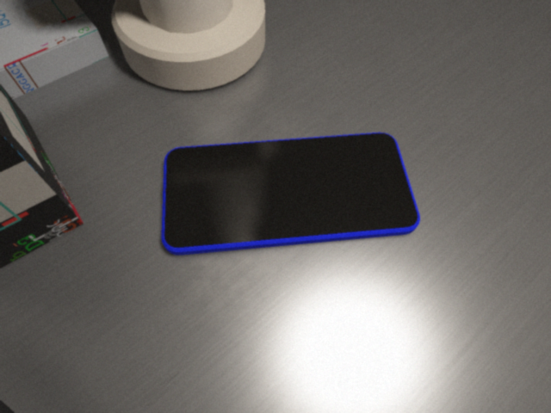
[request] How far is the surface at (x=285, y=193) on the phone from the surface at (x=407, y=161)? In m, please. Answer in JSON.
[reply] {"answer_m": 0.092}
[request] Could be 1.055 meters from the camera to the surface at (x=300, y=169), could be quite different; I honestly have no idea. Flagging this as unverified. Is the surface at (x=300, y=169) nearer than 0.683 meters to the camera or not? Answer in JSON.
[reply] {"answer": true}
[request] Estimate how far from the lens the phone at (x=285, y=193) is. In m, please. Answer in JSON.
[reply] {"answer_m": 0.256}
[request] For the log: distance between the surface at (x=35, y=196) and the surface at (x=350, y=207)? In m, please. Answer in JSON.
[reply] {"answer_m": 0.179}
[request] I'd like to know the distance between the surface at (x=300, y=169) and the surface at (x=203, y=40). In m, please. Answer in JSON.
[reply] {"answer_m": 0.117}
